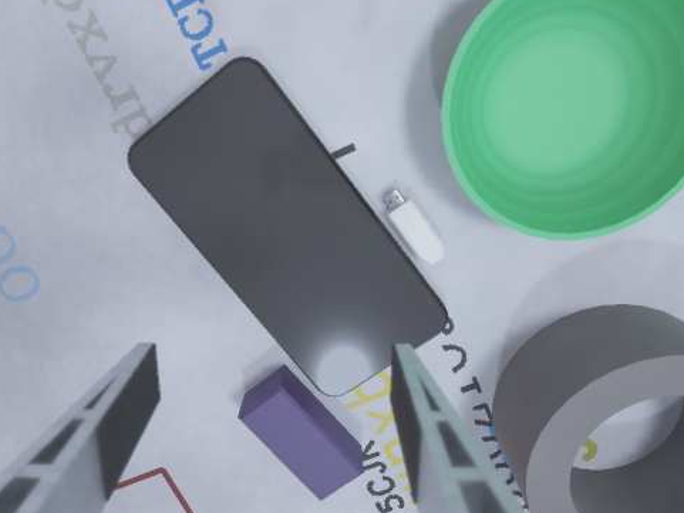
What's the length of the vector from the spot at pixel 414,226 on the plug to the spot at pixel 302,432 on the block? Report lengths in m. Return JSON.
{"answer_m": 0.11}
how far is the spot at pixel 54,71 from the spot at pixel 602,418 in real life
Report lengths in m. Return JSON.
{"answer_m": 0.27}
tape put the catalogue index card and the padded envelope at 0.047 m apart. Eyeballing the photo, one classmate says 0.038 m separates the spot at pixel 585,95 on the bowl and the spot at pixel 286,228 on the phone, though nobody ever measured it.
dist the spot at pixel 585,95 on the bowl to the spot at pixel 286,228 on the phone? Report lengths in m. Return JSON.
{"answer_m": 0.138}
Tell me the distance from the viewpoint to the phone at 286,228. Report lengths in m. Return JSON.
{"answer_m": 0.228}
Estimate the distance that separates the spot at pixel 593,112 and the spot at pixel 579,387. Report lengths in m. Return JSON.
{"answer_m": 0.113}
